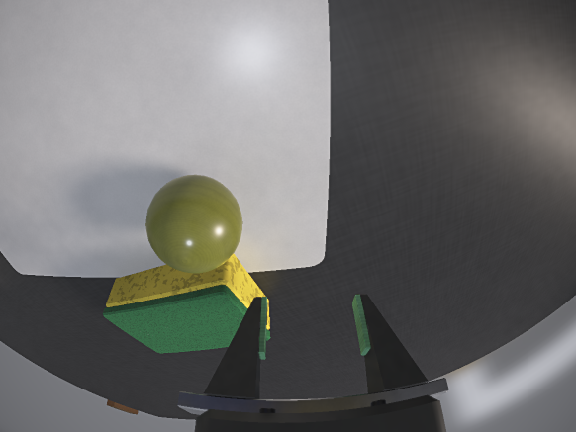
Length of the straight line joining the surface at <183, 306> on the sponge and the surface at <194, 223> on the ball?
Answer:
6.2 centimeters
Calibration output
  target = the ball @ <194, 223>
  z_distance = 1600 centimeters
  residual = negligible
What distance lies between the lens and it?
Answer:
That 1600 centimeters doesn't fit this picture. I'd estimate 8.4 centimeters.
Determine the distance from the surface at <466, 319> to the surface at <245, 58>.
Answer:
35.7 centimeters
